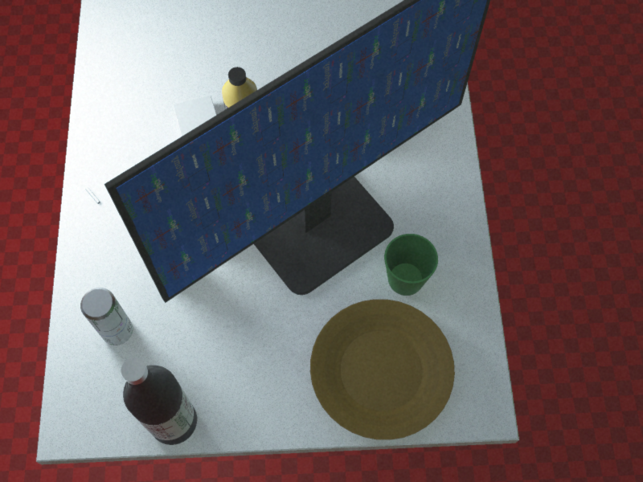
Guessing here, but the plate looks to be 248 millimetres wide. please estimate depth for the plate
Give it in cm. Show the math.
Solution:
Physical size ~ 23.0 cm
Edges: (310, 369), (454, 369)
Size in the image = 454 - 310 = 144 px
Focal length ~ 810 px
Depth = focal length * physical size / size in the image = 810 * 23.0 / 144 = 129.4 cm
